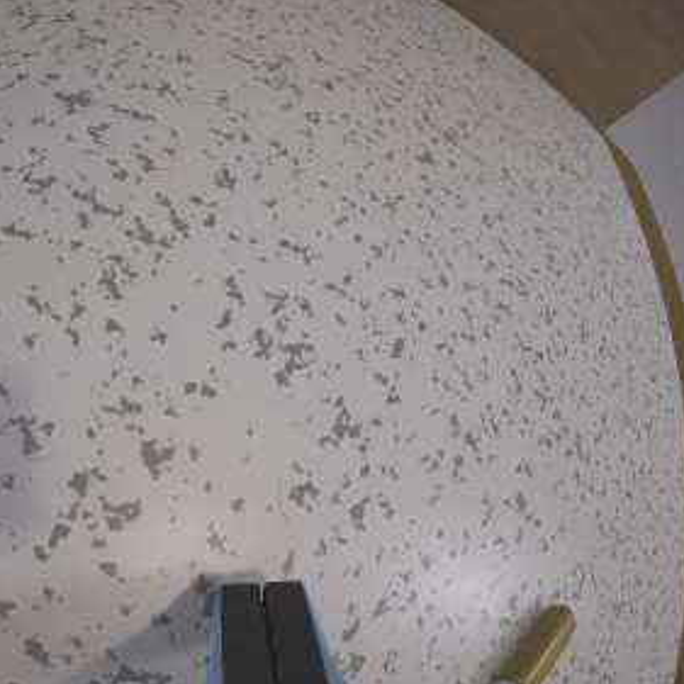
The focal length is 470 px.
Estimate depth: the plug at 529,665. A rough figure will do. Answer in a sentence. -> The z-distance from the camera to the plug at 529,665 is 5 inches.
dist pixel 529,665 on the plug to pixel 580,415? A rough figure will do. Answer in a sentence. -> As the crow flies, pixel 529,665 on the plug to pixel 580,415 is 5 inches.
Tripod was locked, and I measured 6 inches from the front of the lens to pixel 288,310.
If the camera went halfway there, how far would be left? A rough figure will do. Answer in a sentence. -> Going by the figure you gave, it's 3 inches.
